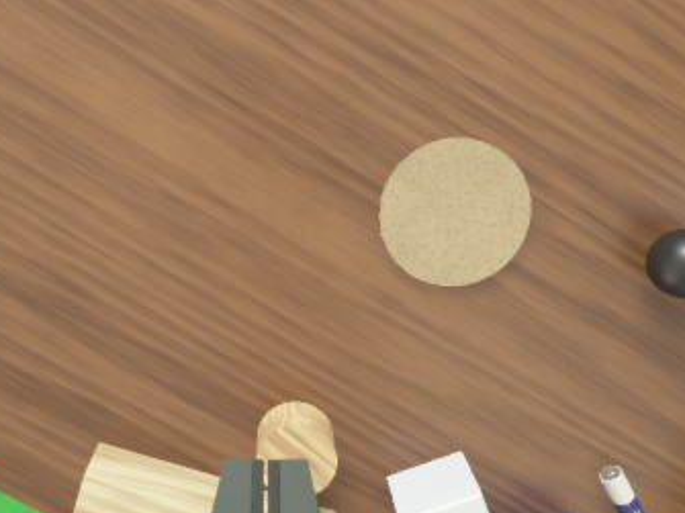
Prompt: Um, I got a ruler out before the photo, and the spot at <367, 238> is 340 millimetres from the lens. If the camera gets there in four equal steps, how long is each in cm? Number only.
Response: 8.5

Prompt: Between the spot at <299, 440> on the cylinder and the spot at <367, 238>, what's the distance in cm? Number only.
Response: 9.6

